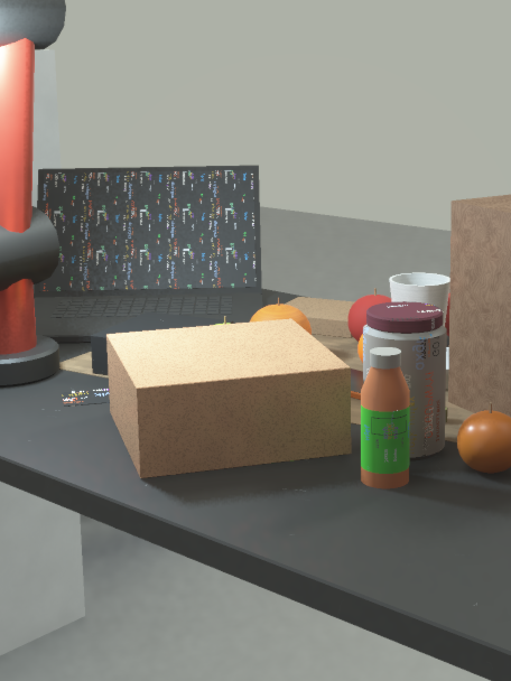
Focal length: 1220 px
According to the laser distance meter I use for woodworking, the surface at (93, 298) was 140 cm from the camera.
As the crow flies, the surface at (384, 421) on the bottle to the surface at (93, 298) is 63 cm.
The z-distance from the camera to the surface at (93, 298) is 140 cm.
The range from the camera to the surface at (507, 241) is 93 cm.
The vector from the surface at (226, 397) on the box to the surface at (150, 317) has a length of 33 cm.
